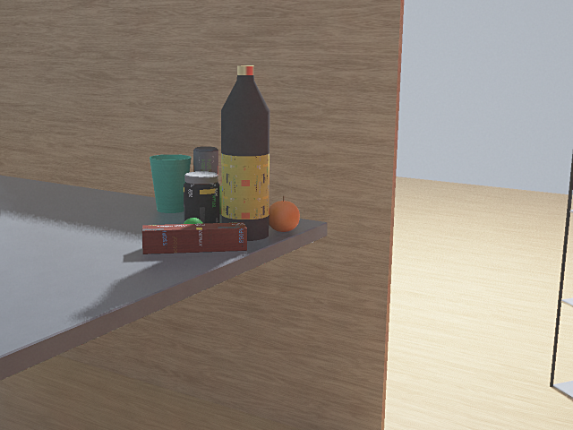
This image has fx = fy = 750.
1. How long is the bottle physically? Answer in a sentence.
The longest visible dimension of the bottle is 28 cm.
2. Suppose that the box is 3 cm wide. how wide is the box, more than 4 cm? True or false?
False.
